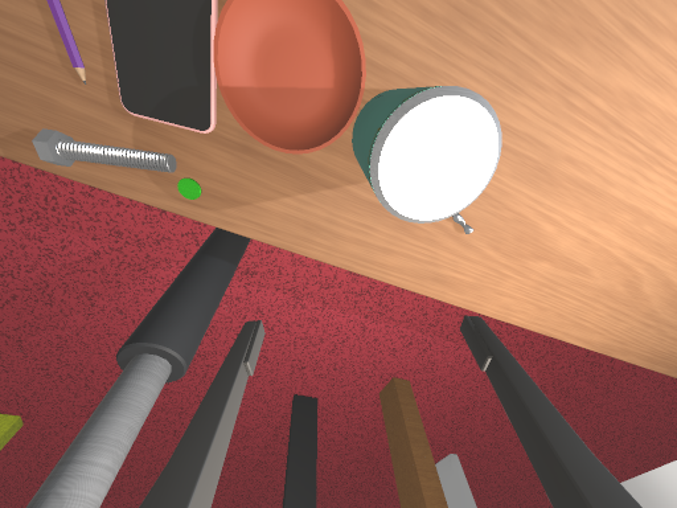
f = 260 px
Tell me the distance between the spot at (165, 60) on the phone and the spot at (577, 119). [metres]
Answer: approx. 0.352 meters
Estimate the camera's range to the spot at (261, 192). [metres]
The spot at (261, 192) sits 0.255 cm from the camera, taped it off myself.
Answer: 0.255 cm can't be right. It looks like about 0.255 meters.
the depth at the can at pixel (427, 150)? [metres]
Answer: approx. 0.137 meters
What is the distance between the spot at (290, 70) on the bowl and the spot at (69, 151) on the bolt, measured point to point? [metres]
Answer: approx. 0.191 meters
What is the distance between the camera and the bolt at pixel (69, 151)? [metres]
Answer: approx. 0.208 meters
